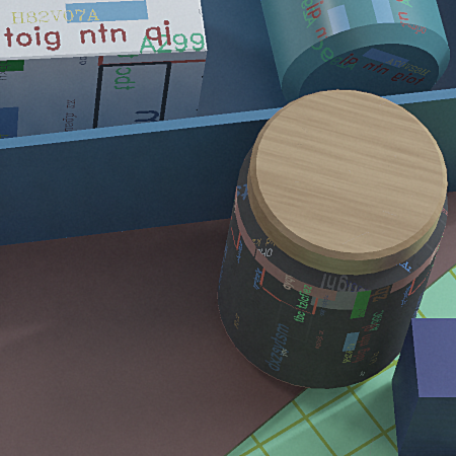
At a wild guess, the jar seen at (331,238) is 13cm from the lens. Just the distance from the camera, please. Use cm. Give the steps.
True span ≈ 7.8 cm
Edges: (231, 219), (434, 259)
Span in the image = √((434 - 231)² + (259 - 219)²) = 207 px
Focal length ≈ 2770 px
Distance from the camera = focal length · true span / span in the image = 2770 · 7.8 / 207 = 104.4 cm
